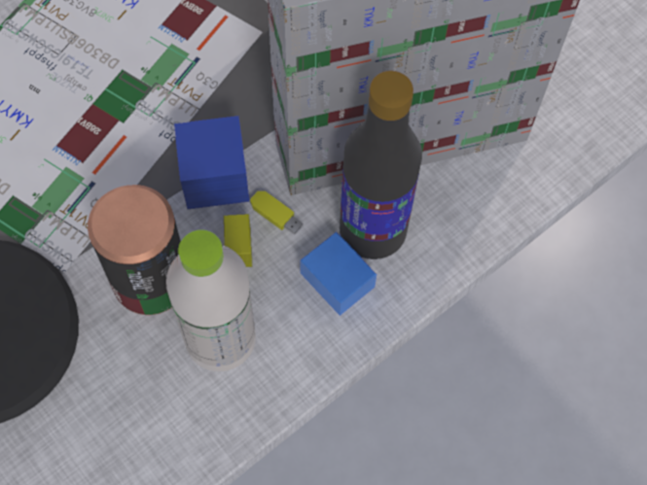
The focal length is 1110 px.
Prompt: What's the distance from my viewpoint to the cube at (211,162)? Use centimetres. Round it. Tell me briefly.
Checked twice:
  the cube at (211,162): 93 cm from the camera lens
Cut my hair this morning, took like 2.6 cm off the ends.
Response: That's 93 cm.

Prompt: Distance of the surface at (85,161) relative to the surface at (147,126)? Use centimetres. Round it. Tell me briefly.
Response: 6 cm

